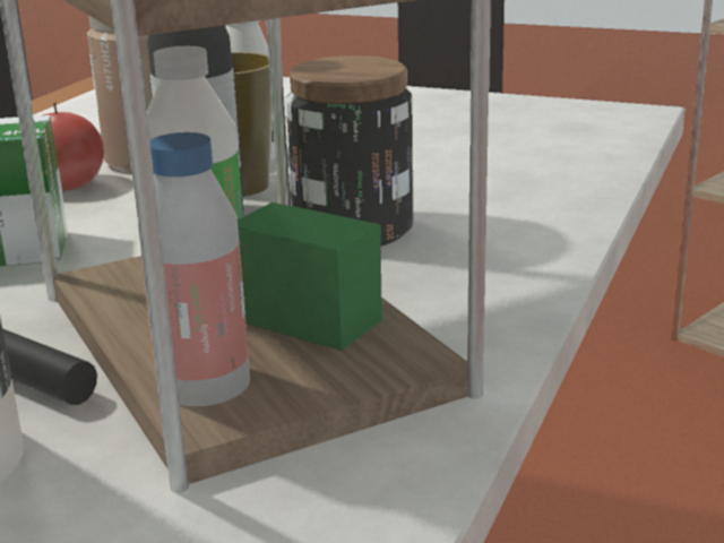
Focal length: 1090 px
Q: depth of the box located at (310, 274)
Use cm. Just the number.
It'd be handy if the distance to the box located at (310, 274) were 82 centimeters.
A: 59.4
